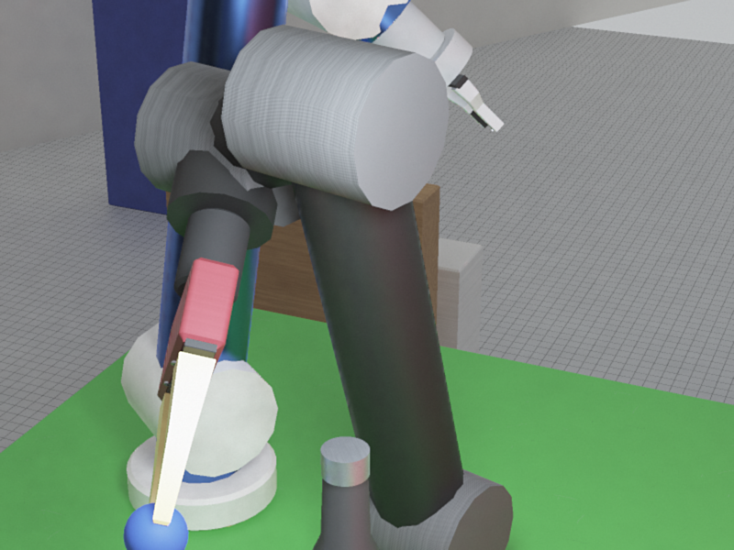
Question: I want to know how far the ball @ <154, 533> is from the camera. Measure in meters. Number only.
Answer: 0.839

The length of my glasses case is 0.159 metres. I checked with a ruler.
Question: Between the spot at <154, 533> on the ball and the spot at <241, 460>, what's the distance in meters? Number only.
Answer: 0.432

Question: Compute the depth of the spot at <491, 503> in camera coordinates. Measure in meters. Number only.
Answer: 1.099

